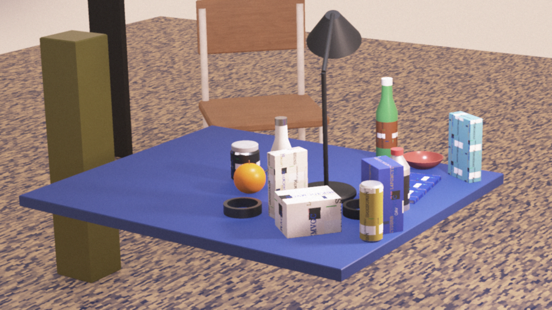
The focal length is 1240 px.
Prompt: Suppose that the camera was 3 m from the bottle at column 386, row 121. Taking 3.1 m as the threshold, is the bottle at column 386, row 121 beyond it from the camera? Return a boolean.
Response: false

